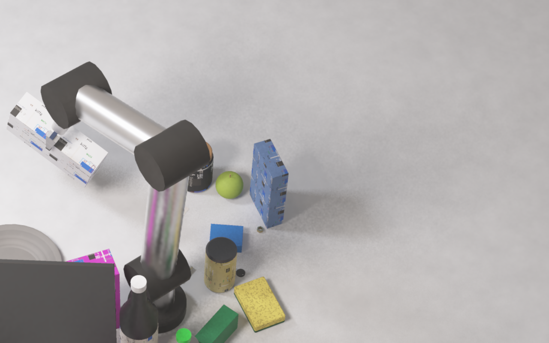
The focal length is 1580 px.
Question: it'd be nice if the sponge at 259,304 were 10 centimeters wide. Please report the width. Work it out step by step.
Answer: Depth ~ 332.0 cm
Endpoints: (244, 312), (274, 296)
Span in pixels = sqrt((274 - 244)**2 + (312 - 296)**2) = 34 px
Physical span = depth * span in pixels / focal length = 332.0 * 34 / 1580 = 7.1 cm
